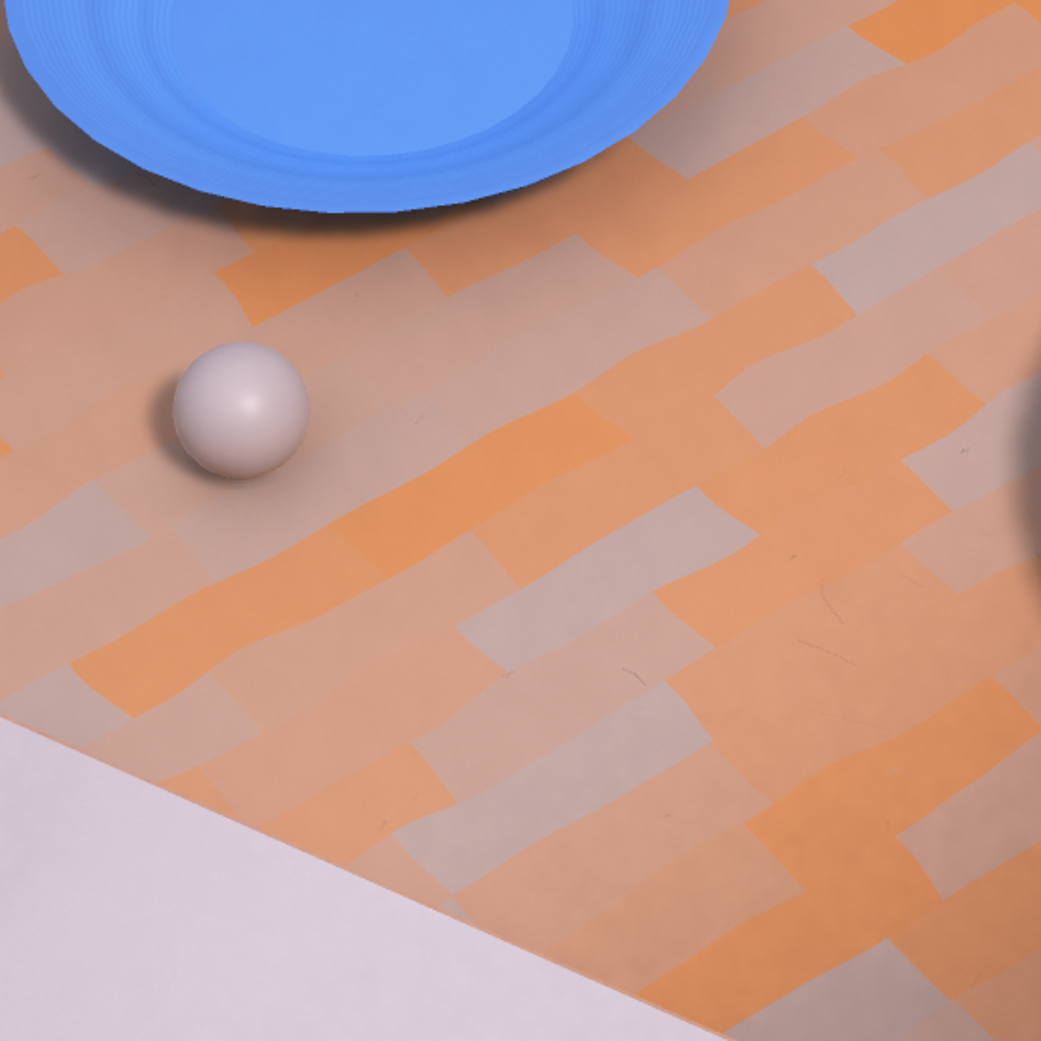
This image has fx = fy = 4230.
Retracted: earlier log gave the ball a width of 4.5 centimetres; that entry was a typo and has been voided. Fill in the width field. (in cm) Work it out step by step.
Distance from the camera ≈ 76.9 cm
Edge pixels: (172, 410), (309, 410)
Span in the image = 309 - 172 = 137 px
Actual span = distance from the camera * span in the image / focal length = 76.9 * 137 / 4230 = 2.5 cm
